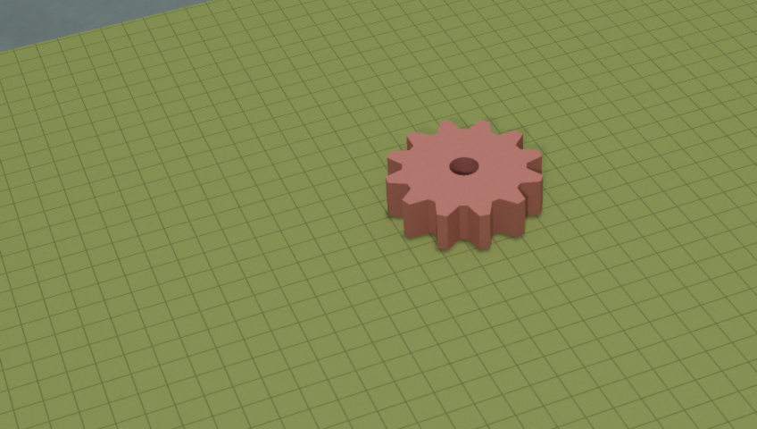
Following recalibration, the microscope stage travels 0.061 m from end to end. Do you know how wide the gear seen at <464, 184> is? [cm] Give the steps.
Depth ≈ 45.5 cm
Opposite edges: (386, 184), (542, 184)
Span in the image = 542 − 386 = 156 px
Focal length ≈ 1450 px
True span = depth × span in the image ÷ focal length = 45.5 × 156 ÷ 1450 = 4.9 cm
